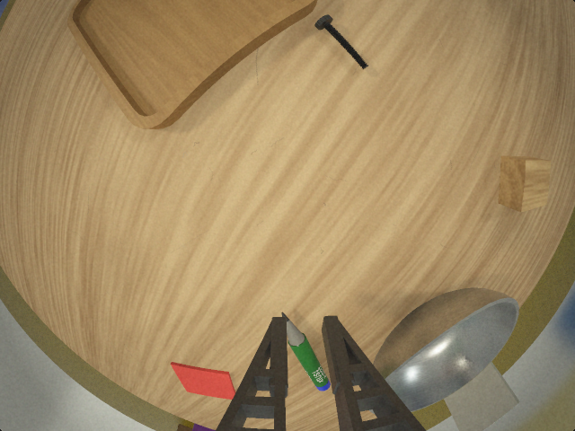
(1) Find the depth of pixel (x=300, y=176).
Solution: 10.6cm
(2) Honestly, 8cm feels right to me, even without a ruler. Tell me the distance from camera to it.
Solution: 10.6cm
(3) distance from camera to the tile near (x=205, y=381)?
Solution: 15.7cm
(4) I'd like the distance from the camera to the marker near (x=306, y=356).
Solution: 13cm
